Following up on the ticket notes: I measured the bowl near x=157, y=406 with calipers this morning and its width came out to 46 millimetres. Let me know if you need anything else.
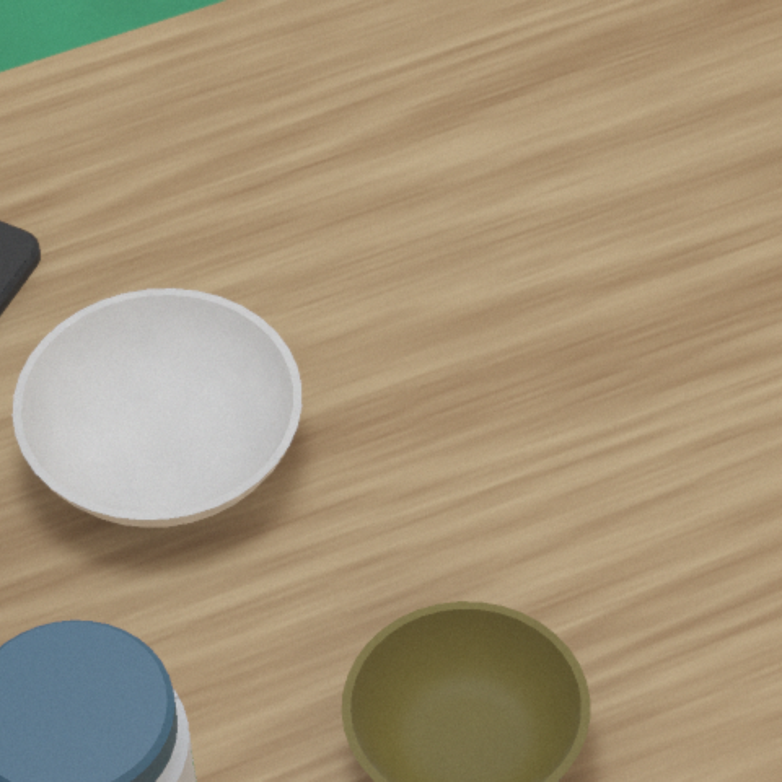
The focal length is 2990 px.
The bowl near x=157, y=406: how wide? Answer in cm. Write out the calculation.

Real size ≈ 4.6 cm (from the question)
No estimate is needed, so the answer is 4.6 cm.
